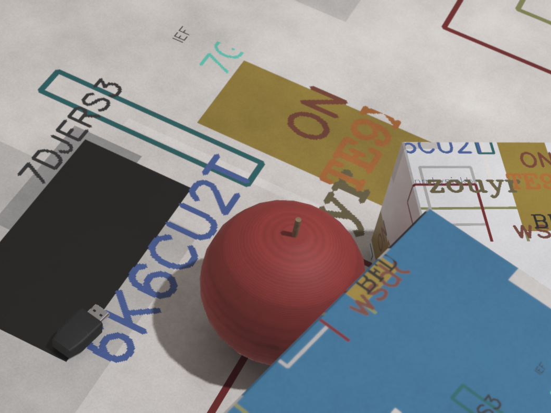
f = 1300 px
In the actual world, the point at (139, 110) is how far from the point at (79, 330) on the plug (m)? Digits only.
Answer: 0.141
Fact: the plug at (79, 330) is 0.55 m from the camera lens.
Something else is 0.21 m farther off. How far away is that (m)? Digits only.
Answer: 0.76
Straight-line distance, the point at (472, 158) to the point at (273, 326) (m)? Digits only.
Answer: 0.114
